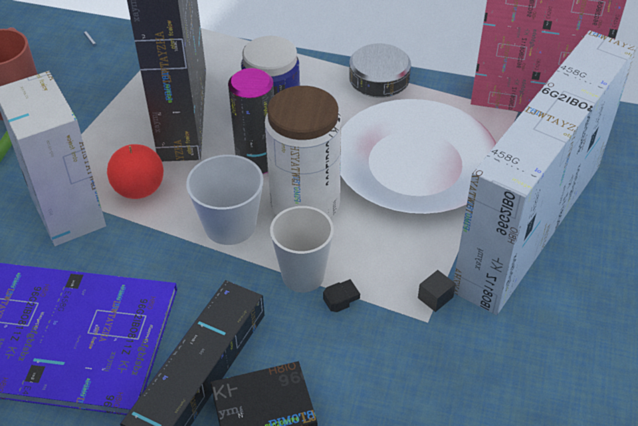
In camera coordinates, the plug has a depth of 0.957 m.
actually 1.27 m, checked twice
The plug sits 1.27 m from the camera.
